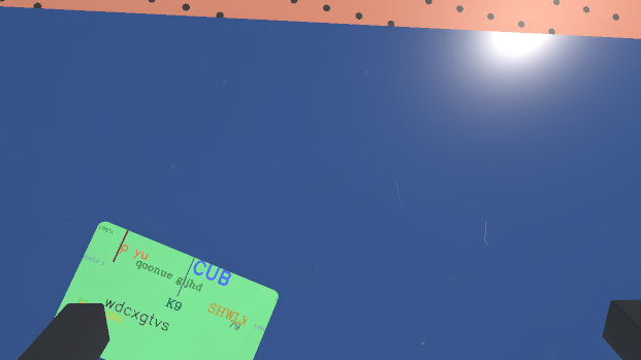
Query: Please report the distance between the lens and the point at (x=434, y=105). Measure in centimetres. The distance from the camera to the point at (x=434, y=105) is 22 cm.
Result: Depth: 22 cm.
